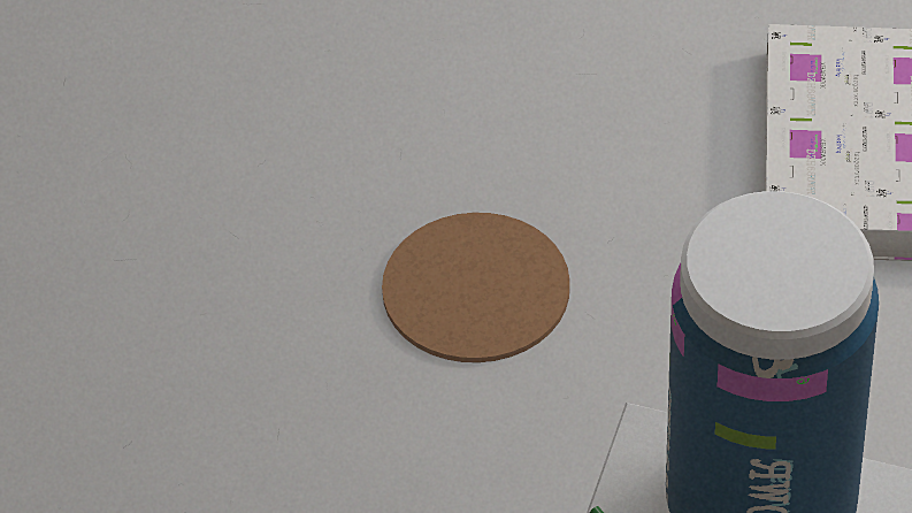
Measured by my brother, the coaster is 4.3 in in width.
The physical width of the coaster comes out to 4.3 in.
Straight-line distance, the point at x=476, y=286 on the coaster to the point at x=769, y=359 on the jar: 24 in.
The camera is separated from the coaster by 73.8 in.
